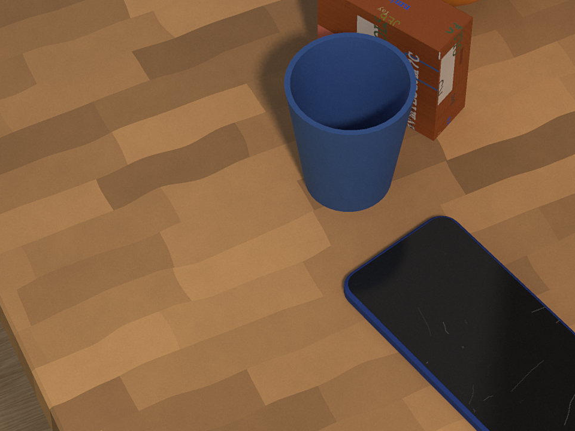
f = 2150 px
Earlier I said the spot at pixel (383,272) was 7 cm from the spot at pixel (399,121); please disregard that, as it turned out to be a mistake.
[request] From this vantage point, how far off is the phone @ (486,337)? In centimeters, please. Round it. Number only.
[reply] 109
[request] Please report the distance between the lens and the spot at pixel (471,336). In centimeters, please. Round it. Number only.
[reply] 109
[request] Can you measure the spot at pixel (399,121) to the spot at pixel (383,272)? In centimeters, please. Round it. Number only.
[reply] 8
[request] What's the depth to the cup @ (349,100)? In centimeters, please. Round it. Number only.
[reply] 114
